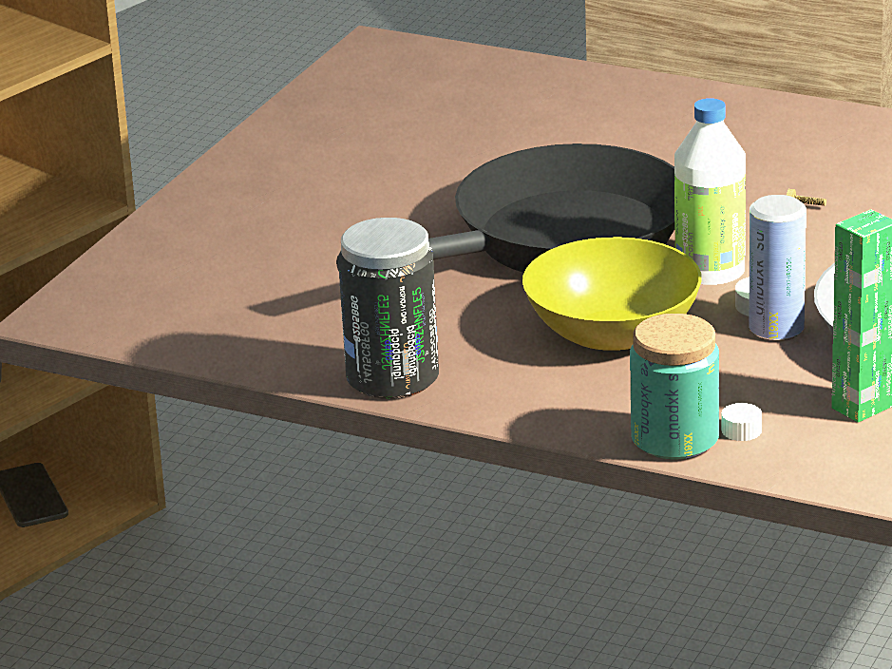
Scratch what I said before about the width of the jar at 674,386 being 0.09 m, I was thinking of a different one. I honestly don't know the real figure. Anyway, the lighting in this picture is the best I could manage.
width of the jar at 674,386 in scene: 0.08 m
